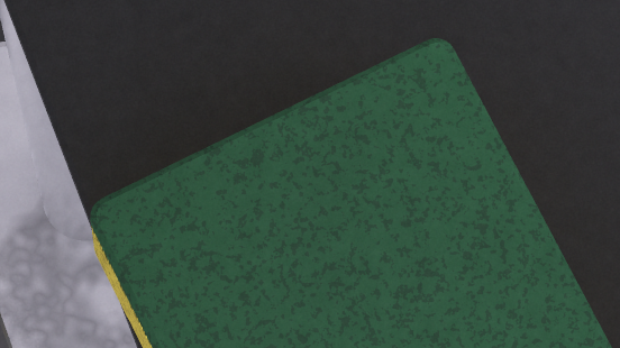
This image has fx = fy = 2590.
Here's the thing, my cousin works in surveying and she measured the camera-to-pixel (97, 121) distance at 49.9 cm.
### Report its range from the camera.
49.9 cm.

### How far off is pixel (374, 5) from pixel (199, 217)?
Straight line: 7 cm.

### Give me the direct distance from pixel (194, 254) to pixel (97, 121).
5.2 cm

